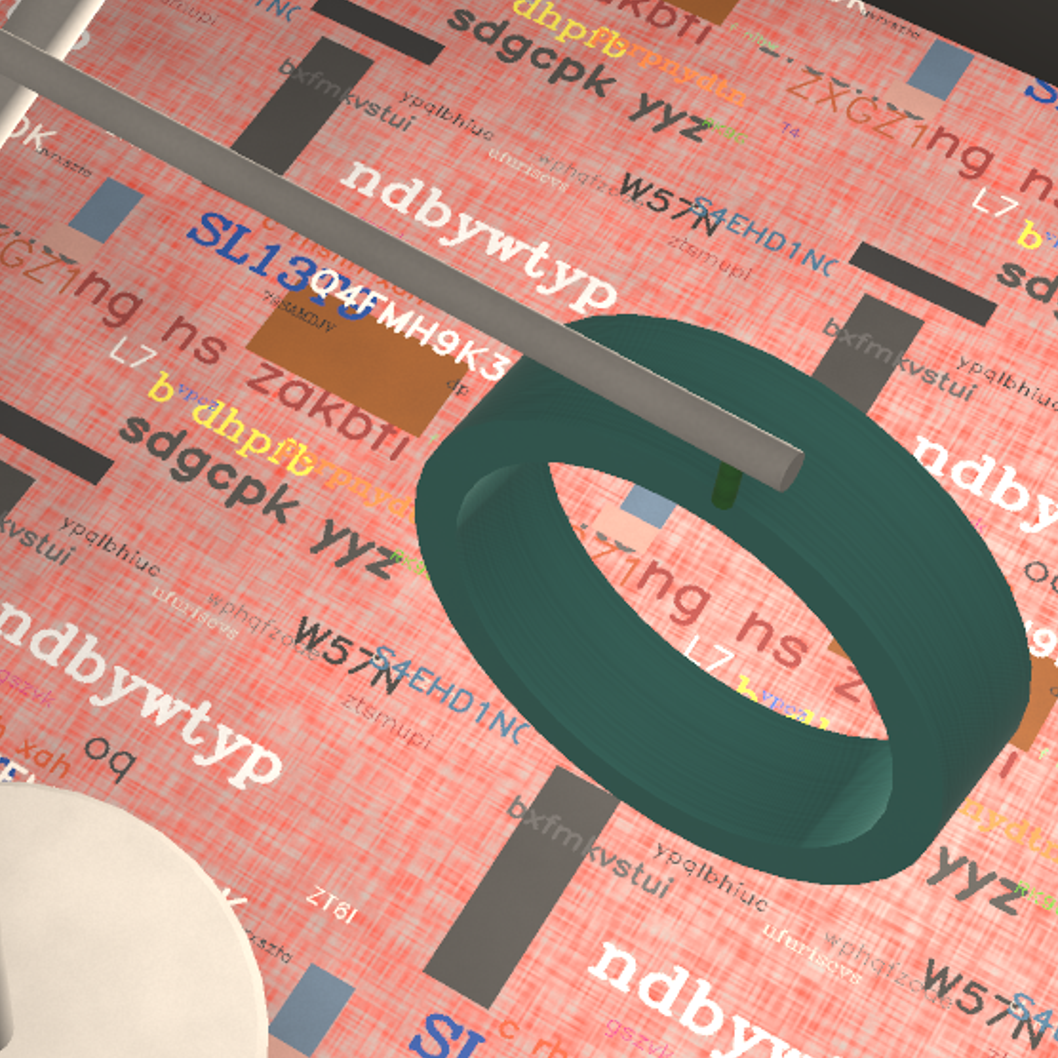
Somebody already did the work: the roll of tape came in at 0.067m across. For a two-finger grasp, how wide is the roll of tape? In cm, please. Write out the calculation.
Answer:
Real span ≈ 6.7 cm (from the question)
So the width is 6.7 cm.
